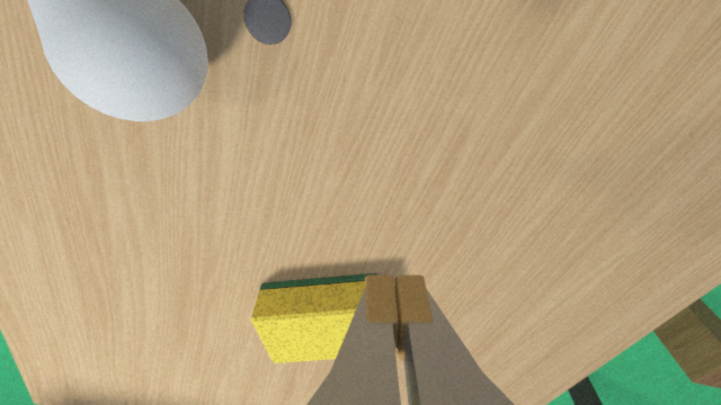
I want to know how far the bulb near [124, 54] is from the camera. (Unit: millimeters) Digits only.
117
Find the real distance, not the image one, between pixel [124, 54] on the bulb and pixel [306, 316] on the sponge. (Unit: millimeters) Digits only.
177
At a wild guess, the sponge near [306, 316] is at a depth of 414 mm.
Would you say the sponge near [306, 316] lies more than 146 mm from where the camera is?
Yep.
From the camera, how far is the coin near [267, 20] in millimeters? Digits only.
155
